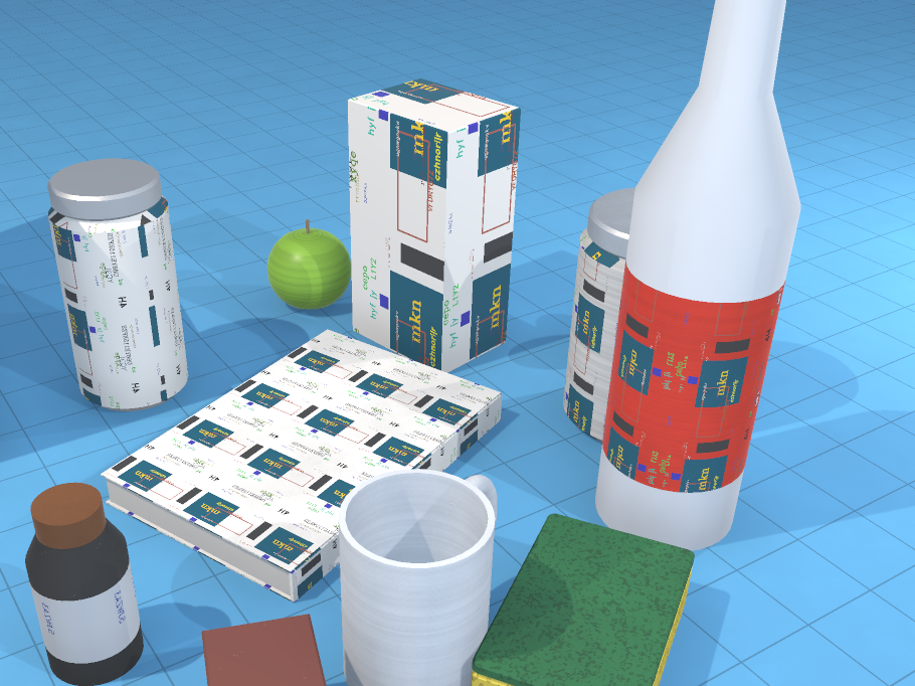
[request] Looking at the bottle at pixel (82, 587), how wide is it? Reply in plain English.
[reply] Close to 4.2 centimetres.
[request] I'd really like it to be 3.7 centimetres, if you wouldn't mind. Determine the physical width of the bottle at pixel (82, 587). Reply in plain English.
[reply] 4.2 centimetres wide.
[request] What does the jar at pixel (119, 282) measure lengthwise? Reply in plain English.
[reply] 15.5 centimetres, roughly.
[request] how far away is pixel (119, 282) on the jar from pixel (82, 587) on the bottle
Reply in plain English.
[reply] 22.8 centimetres
